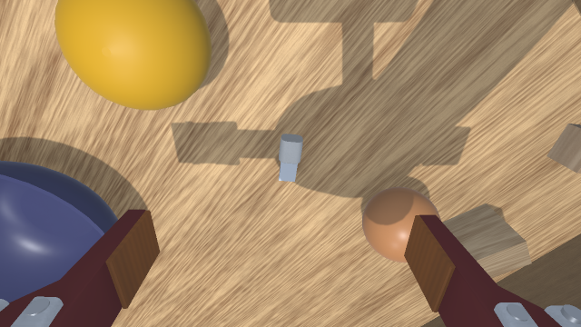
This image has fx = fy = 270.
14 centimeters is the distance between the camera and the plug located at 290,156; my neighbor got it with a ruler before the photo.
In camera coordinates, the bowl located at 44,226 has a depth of 17 centimeters.
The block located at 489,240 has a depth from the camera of 16 centimeters.
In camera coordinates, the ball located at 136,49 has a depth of 8 centimeters.
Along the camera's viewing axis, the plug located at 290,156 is 14 centimeters out.
